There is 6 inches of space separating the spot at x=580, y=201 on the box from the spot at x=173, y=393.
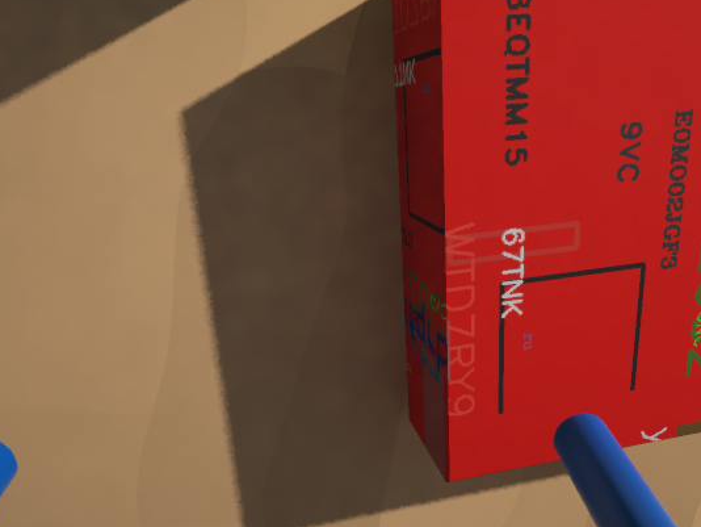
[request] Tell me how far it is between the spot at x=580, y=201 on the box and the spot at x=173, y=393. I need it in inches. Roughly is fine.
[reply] I get 6 inches.
